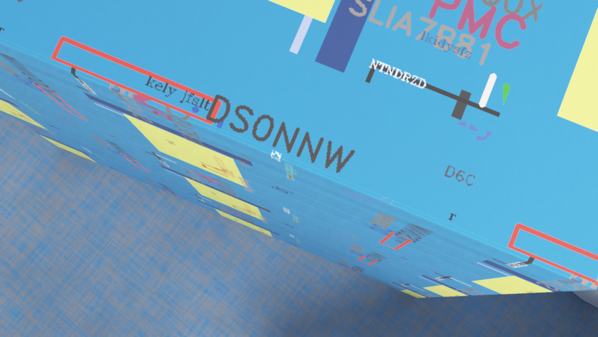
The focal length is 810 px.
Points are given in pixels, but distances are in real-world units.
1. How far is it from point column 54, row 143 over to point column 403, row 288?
In the real scene, point column 54, row 143 and point column 403, row 288 are separated by 15.6 centimeters, point to point.
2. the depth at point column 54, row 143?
The camera sees point column 54, row 143 at a depth of 34.3 centimeters.
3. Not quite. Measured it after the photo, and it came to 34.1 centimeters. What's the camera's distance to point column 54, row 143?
Measured from the camera, point column 54, row 143 is 34.1 centimeters away.
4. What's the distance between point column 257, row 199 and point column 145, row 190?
The distance from point column 257, row 199 to point column 145, row 190 is 14.2 centimeters.
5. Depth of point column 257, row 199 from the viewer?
In camera coordinates, point column 257, row 199 has a depth of 21.4 centimeters.
